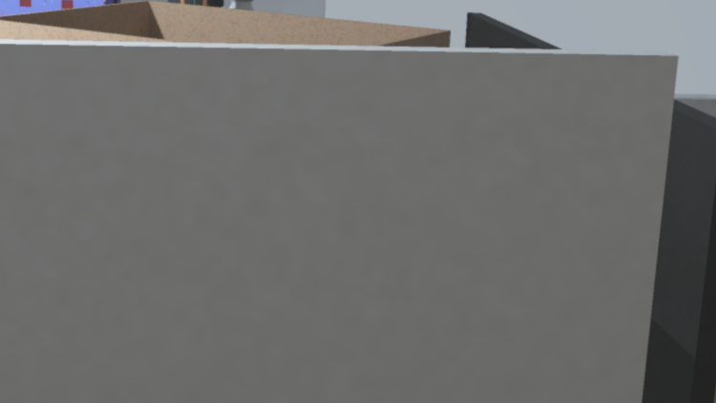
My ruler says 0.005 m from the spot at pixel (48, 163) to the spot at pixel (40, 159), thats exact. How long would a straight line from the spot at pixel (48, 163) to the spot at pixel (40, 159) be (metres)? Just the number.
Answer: 0.005
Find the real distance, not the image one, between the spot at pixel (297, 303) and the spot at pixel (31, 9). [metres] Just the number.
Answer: 0.592
